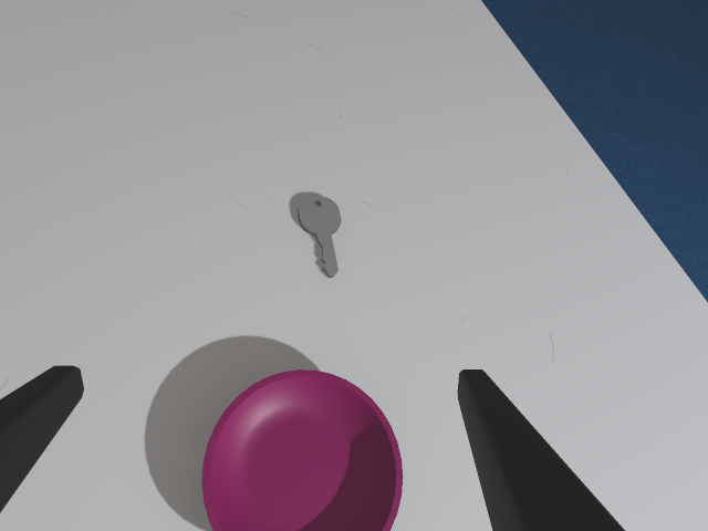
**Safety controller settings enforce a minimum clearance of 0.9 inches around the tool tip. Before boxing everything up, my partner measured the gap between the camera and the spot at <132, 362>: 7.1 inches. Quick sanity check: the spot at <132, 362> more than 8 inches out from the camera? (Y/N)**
N

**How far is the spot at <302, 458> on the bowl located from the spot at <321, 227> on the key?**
~3.6 inches

